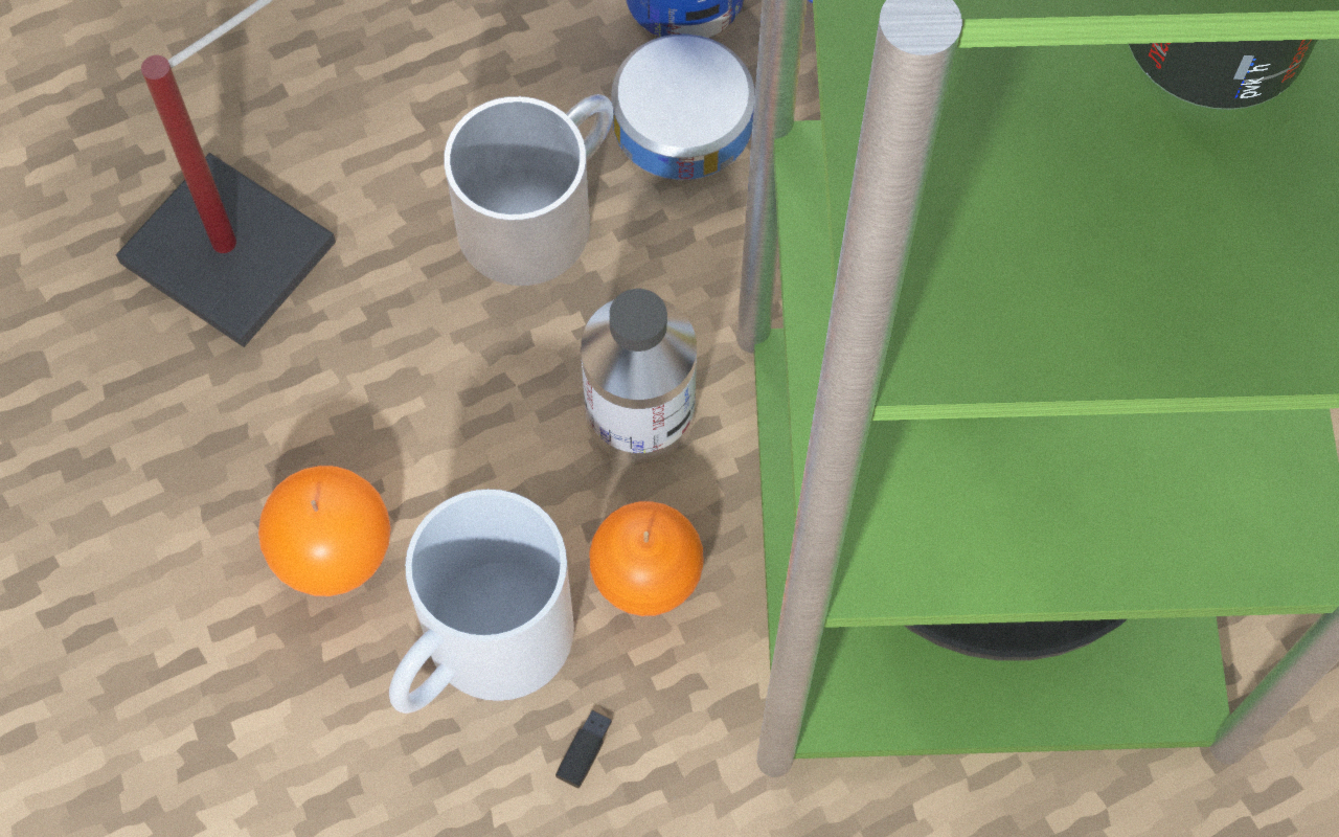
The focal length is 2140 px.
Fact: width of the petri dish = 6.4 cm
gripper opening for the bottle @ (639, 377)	5.9 cm
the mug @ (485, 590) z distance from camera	117 cm
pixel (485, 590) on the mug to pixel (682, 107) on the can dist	31 cm
